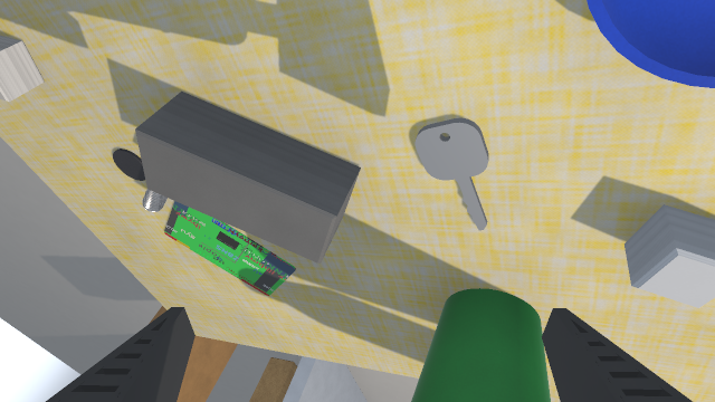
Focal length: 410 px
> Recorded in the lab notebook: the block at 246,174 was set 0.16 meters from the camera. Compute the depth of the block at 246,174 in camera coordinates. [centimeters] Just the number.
16
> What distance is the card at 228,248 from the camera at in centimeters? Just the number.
26.3
